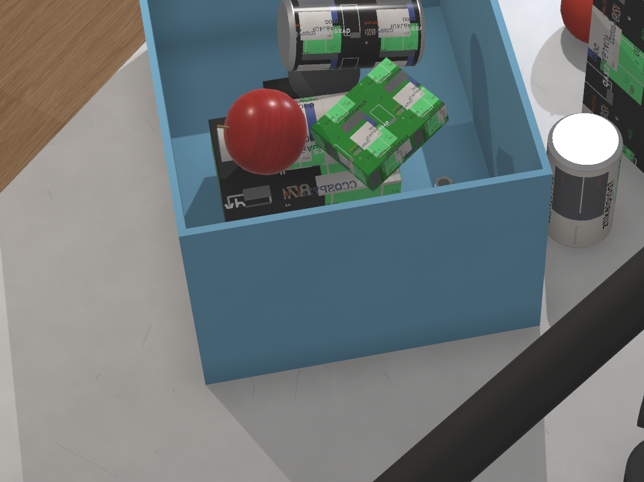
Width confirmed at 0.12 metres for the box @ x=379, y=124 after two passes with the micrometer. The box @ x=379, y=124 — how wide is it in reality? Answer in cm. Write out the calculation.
Real size = 12.0 cm (given)
So the width is 12.0 cm.
